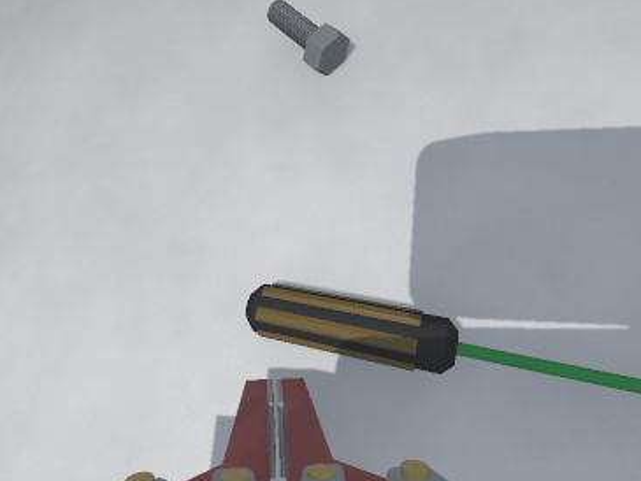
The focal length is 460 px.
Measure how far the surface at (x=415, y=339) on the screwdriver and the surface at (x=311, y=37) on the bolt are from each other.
~113 mm

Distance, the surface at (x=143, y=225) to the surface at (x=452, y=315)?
~117 mm

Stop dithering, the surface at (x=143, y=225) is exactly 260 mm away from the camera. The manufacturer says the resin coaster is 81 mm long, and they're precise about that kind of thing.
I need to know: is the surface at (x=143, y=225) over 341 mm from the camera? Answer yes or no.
no

